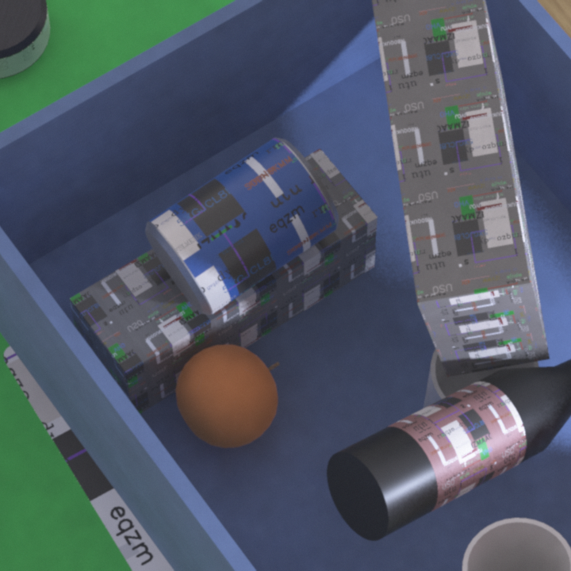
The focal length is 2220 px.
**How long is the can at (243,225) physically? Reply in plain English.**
Around 0.12 m long.

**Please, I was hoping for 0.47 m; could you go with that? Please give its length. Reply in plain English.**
It's 0.12 m long.

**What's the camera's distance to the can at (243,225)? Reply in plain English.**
The camera is 1.44 m from the can at (243,225).

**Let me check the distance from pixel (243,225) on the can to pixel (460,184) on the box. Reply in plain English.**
Estimated: 0.17 m.

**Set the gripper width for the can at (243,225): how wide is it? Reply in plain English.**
Maybe 0.07 m.

